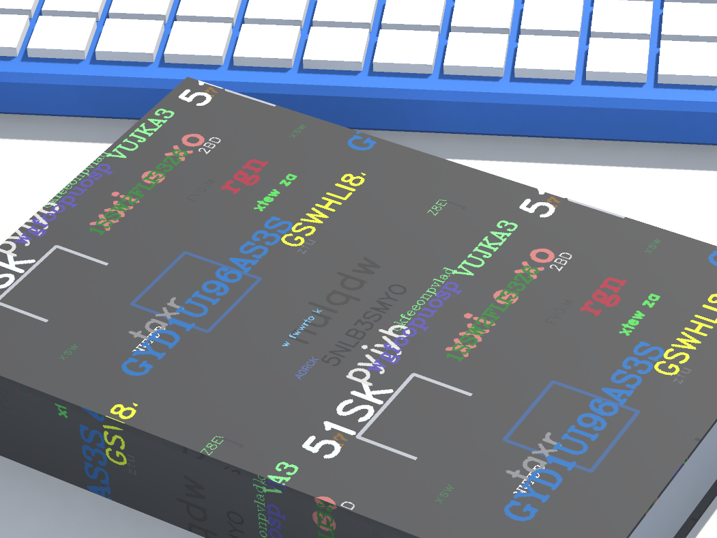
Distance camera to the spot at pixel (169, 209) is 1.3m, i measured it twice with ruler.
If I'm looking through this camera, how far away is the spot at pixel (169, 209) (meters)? 1.3m
